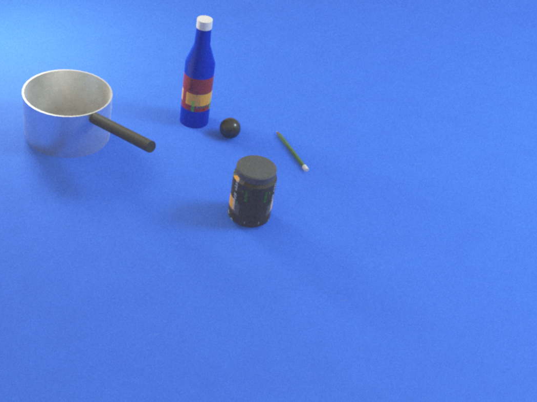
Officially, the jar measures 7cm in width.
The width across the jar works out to 7cm.
